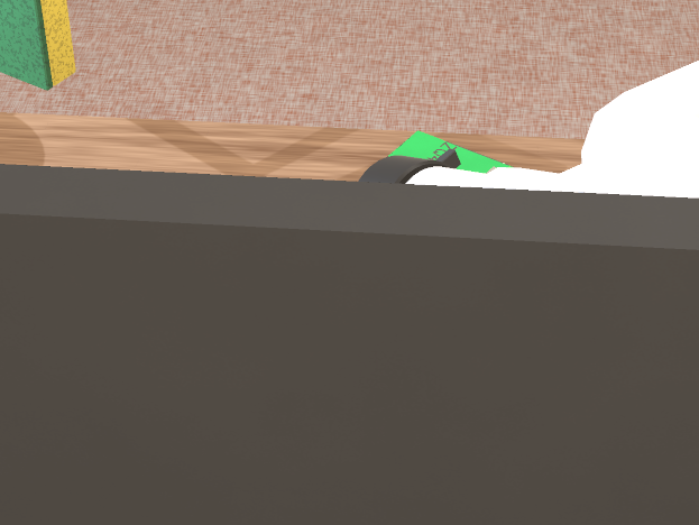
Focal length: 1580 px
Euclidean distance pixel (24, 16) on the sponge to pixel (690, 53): 191.9 centimeters.
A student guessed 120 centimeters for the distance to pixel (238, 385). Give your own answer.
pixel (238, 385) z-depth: 40.4 centimeters.
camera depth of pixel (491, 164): 136.7 centimeters.
